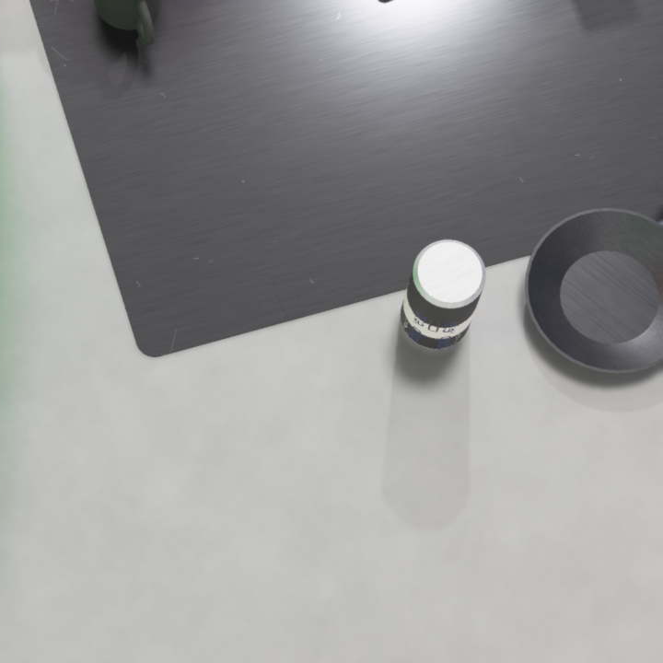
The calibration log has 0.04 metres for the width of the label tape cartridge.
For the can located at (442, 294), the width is 0.06 metres.
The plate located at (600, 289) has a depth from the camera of 2.76 metres.
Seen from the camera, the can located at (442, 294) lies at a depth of 2.64 metres.
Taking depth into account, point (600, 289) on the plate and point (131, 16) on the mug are 0.52 metres apart.
